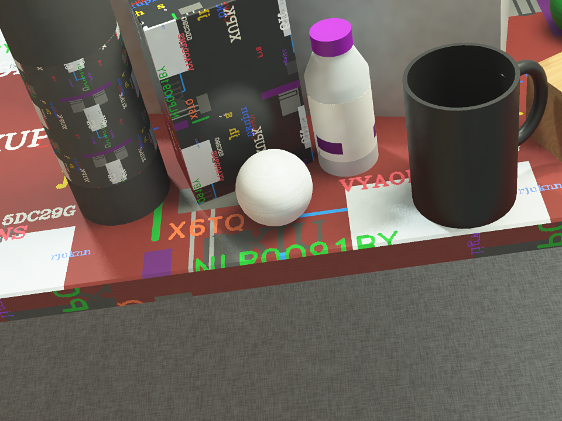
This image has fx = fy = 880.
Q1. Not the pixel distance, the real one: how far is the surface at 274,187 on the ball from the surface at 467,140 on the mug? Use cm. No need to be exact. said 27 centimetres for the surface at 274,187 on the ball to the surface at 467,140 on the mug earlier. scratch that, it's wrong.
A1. 14

